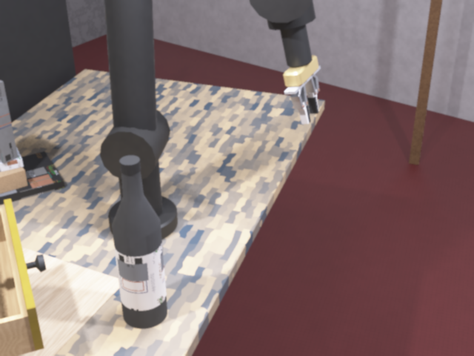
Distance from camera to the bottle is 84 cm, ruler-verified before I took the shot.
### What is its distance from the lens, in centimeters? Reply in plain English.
Seen from the camera, the bottle lies at a depth of 84 cm.

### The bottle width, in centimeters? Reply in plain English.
Width-wise, the bottle comes in at 5.8 cm.

